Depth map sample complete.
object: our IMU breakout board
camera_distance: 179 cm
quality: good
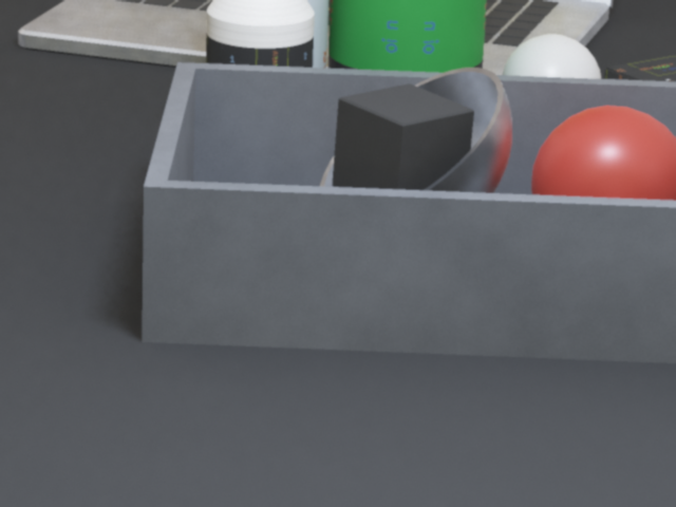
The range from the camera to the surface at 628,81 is 147 cm.
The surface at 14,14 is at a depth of 184 cm.
